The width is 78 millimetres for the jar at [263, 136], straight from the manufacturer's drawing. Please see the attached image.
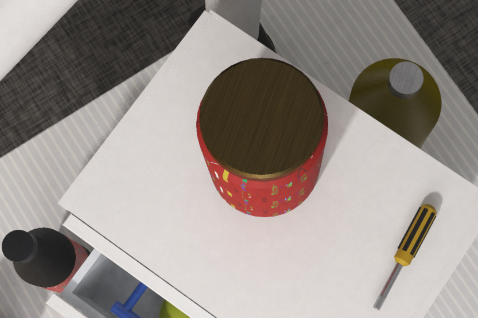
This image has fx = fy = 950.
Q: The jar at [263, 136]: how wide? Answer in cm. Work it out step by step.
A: True size = 7.8 cm (given)
There's nothing to calculate: the width is 7.8 cm.
